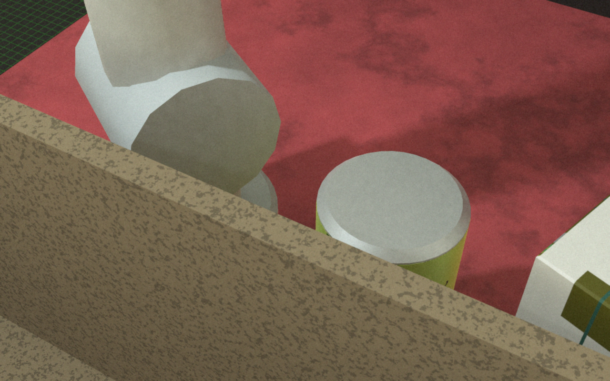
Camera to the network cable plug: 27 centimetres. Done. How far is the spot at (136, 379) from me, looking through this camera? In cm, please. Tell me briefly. Depth: 38 centimetres.
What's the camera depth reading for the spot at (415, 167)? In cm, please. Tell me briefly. 34 centimetres.
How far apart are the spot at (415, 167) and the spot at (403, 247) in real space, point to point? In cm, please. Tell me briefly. Approximately 5 centimetres.
